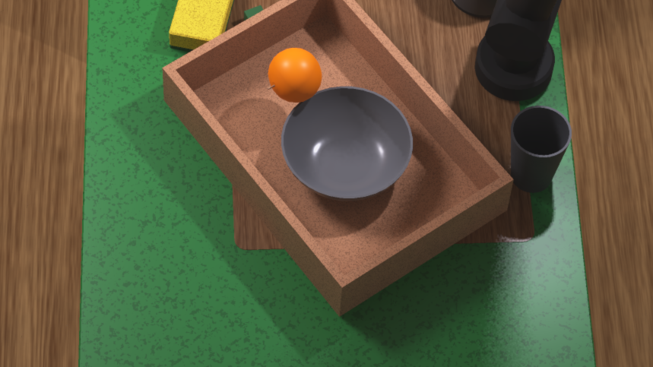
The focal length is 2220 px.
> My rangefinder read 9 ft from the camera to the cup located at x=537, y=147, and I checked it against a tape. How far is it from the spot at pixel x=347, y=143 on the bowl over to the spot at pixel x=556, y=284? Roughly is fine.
~1 ft
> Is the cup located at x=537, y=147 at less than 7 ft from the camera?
no
